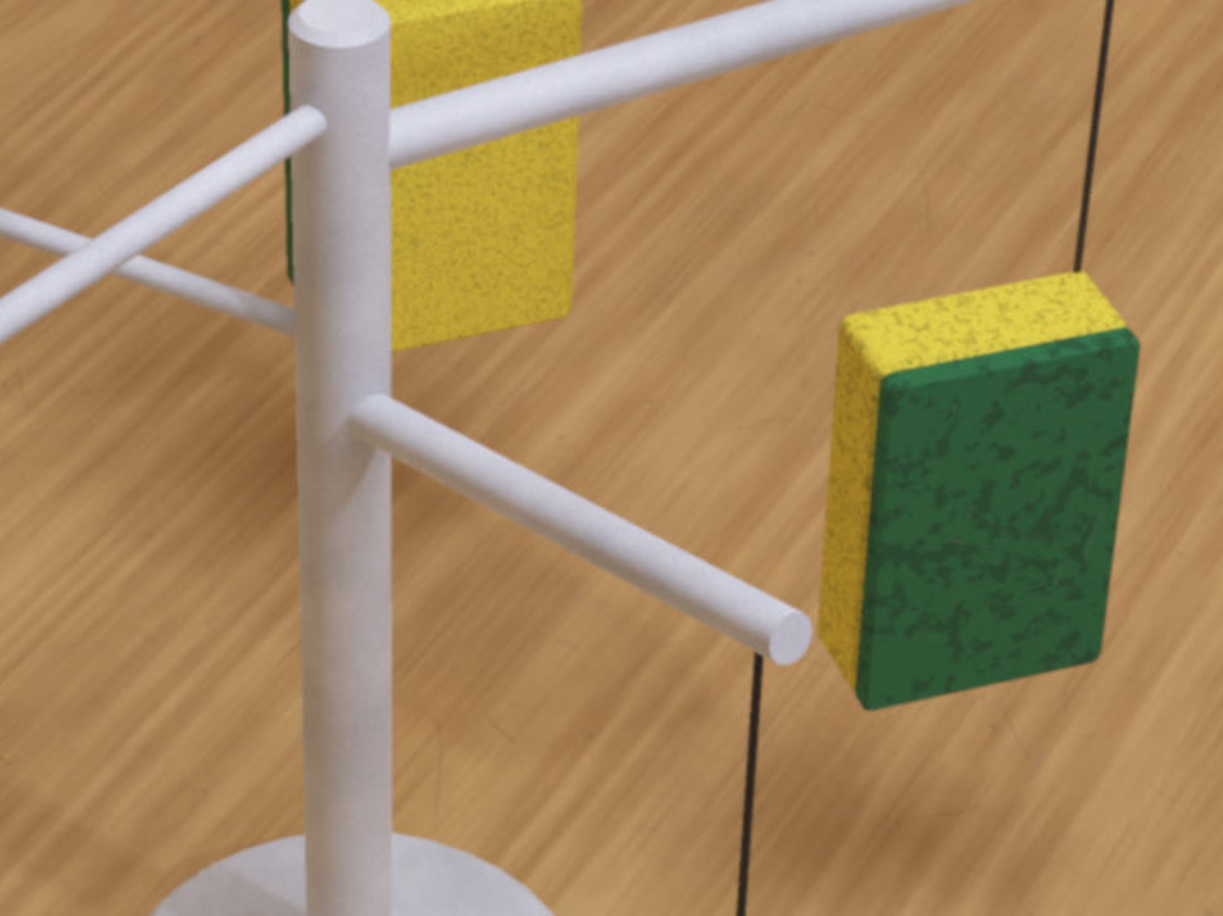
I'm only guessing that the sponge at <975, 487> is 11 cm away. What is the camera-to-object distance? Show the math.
Actual size ≈ 6.4 cm
Edges: (828, 481), (1120, 502)
Size in pixels = √((1120 − 828)² + (502 − 481)²) = 293 px
Focal length ≈ 4070 px
Distance from the camera = focal length × actual size / size in pixels = 4070 × 6.4 / 293 = 88.9 cm
